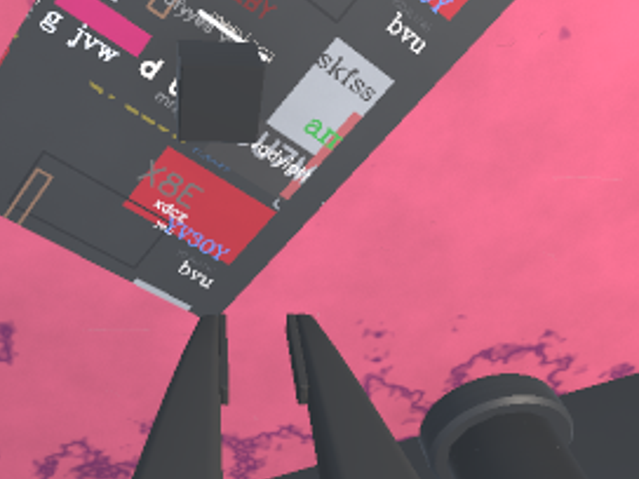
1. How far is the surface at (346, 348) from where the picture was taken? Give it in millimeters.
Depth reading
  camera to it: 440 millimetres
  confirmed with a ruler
The answer is 440 millimetres.
